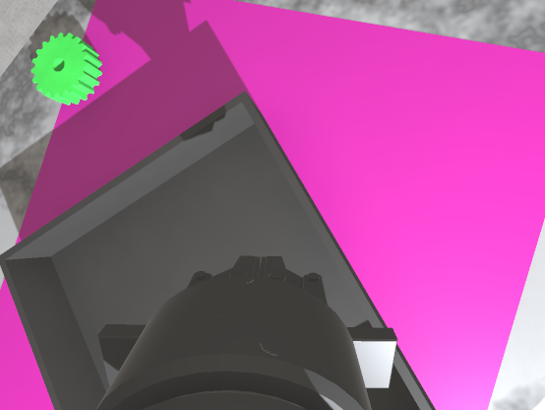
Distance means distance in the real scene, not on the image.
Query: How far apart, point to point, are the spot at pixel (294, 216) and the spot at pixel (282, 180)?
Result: Approximately 28 mm.
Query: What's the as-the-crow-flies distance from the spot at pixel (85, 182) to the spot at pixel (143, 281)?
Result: Approximately 103 mm.
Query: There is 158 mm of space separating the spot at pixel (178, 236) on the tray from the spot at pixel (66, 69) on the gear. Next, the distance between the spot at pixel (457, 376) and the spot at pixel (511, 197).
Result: Approximately 111 mm.
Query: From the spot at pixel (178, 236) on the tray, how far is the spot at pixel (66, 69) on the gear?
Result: 158 mm.
